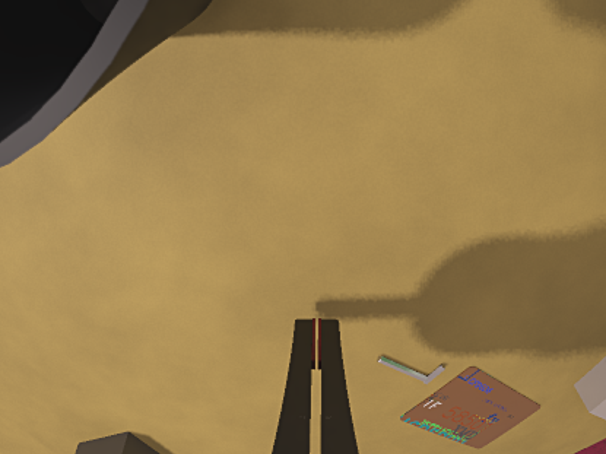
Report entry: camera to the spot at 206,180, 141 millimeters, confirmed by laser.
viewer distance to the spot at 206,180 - 141 millimeters
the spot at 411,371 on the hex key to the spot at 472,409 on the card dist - 65 millimeters
